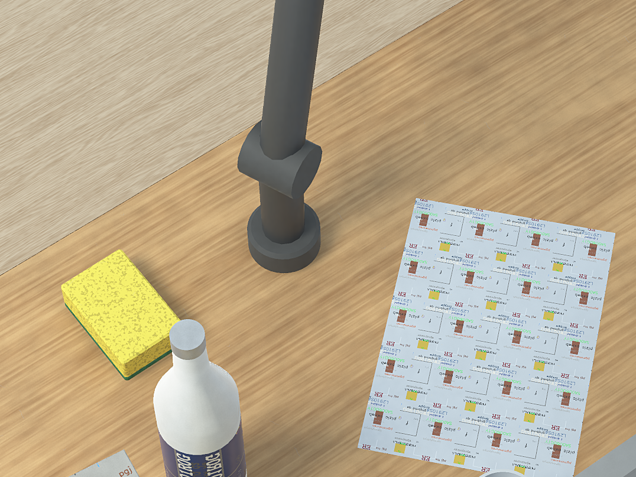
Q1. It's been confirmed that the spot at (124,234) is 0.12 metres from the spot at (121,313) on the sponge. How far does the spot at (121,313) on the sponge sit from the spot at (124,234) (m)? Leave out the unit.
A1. 0.12

